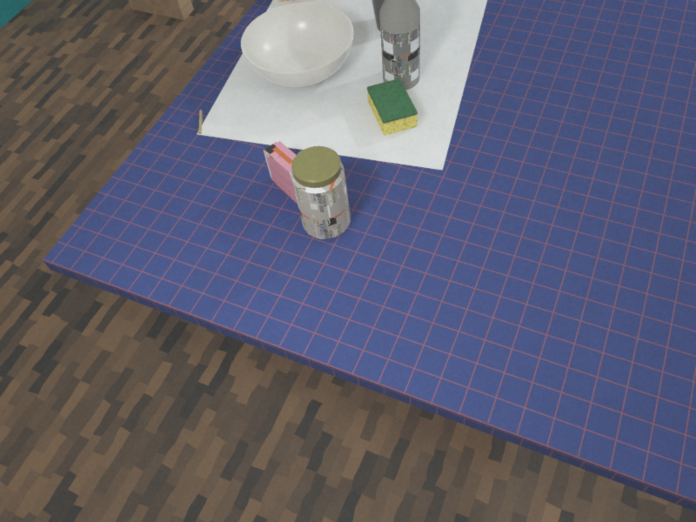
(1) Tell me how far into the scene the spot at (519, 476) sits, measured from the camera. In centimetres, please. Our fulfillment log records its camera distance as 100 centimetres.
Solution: 100 centimetres
